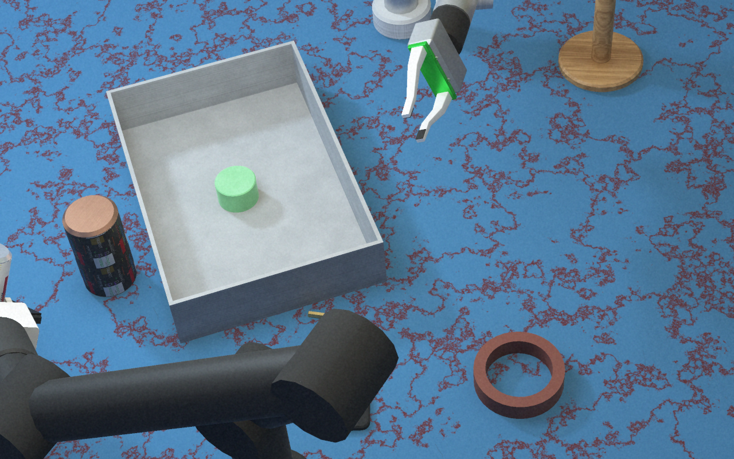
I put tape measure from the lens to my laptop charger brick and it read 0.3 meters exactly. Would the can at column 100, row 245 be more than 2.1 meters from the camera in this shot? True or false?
False.
